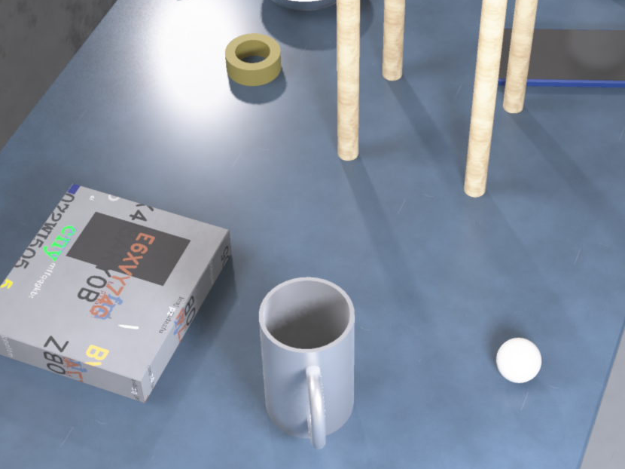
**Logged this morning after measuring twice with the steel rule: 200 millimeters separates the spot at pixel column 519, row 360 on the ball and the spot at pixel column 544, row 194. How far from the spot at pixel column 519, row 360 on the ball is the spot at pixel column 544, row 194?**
200 millimeters

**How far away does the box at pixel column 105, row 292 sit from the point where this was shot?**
1042 millimeters

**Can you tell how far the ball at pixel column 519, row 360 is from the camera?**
991 millimeters

